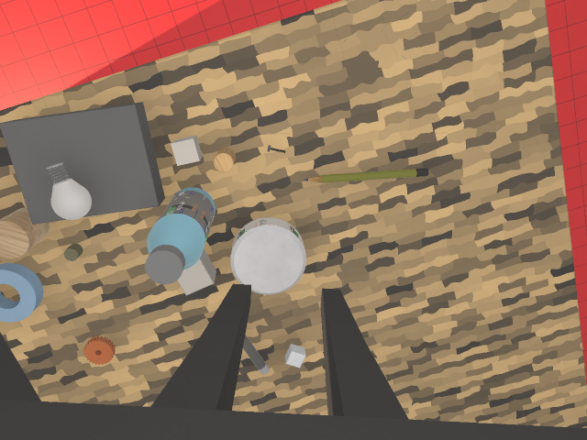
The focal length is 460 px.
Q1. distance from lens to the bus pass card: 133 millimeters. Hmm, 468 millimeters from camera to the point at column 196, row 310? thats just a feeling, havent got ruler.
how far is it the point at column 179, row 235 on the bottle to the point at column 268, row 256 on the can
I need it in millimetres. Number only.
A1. 137

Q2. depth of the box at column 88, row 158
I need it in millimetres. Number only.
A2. 468

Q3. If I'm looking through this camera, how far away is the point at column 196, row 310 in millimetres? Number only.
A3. 568

